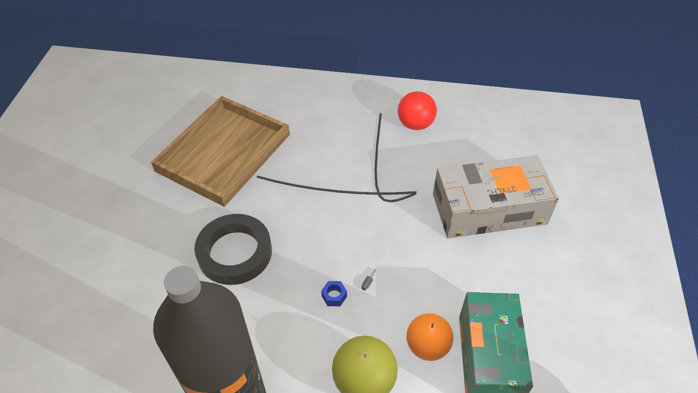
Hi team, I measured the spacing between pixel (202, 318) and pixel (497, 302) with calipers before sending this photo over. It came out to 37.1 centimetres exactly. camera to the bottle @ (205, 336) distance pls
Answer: around 52.2 centimetres
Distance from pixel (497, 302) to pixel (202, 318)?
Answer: 37.1 centimetres
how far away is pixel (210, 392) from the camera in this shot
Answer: around 58.5 centimetres
